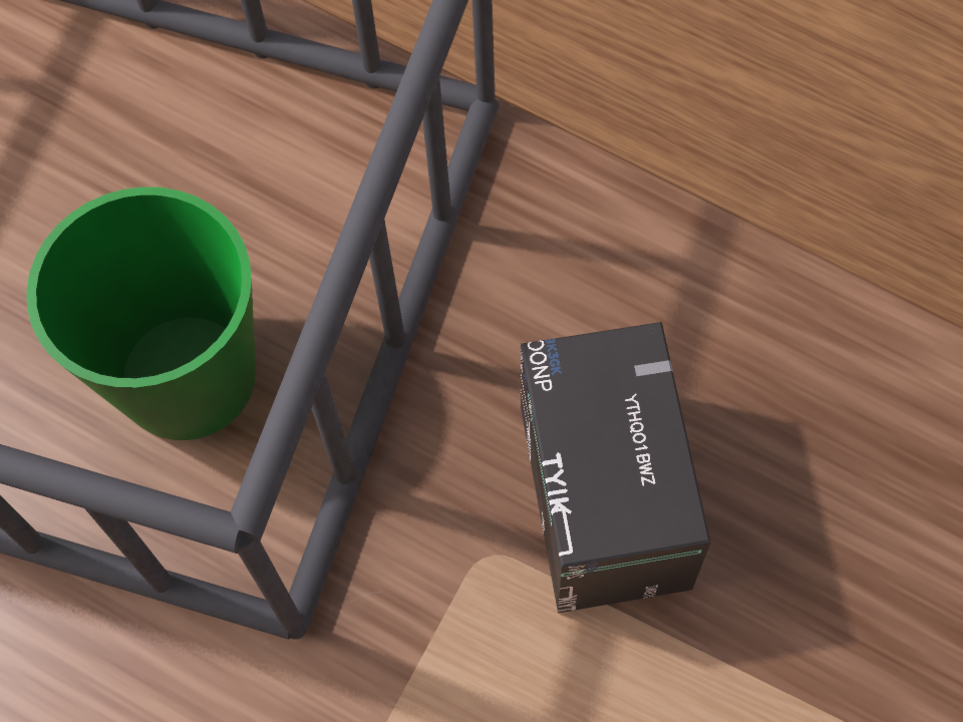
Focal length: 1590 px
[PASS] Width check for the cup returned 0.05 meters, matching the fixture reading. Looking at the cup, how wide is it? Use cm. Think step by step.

Physical span: about 5.0 cm (your figure)
There's nothing to calculate: the width is 5.0 cm.
